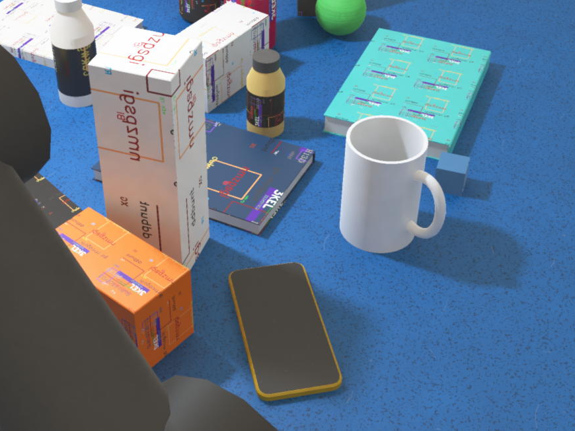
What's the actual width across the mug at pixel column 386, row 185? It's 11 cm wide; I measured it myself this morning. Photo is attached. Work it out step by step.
Real size ≈ 11.0 cm (given)
No estimate is needed, so the answer is 11.0 cm.
